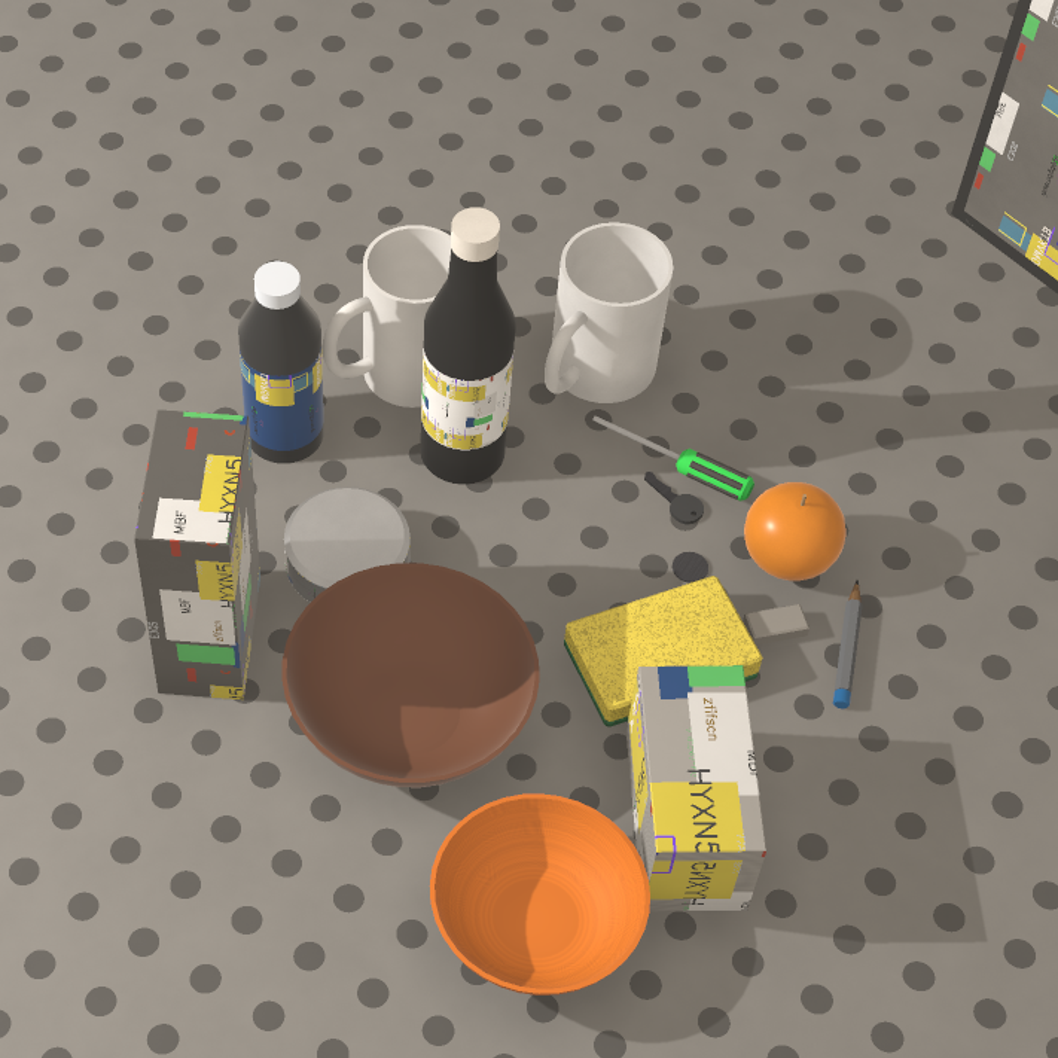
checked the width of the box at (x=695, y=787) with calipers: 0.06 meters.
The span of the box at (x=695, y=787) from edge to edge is 0.06 meters.
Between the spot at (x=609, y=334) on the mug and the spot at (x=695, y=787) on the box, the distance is 0.29 meters.
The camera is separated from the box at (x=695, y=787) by 1.08 meters.
